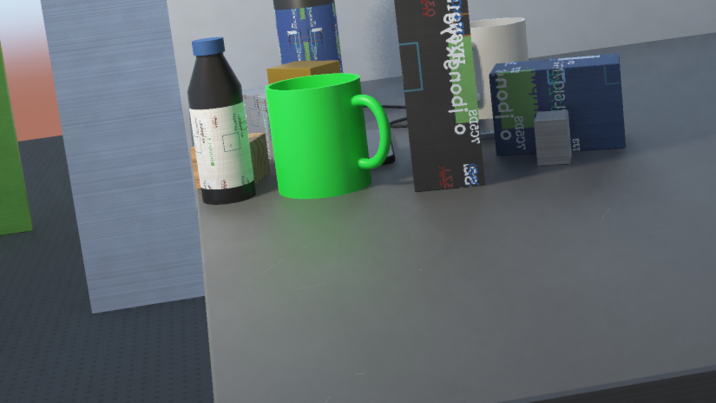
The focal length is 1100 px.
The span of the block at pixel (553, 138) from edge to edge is 31 mm.
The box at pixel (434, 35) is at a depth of 969 mm.
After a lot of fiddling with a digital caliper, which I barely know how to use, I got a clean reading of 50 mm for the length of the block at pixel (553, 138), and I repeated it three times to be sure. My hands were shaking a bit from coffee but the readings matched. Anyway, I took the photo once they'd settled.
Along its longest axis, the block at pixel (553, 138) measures 50 mm.
